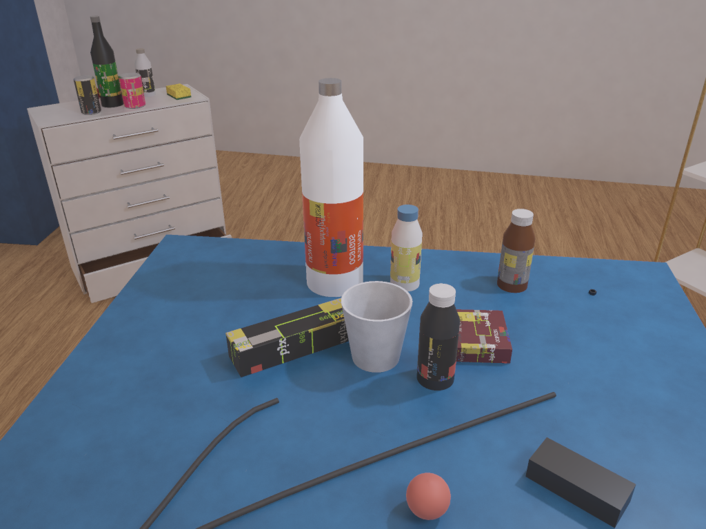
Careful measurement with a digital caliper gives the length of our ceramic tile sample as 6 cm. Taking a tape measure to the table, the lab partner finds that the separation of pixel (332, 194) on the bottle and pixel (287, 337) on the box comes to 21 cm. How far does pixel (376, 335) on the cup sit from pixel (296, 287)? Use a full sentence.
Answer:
Going straight from pixel (376, 335) on the cup to pixel (296, 287) covers 25.2 cm.
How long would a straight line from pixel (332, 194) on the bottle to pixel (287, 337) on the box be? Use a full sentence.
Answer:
Going straight from pixel (332, 194) on the bottle to pixel (287, 337) on the box covers 21 cm.
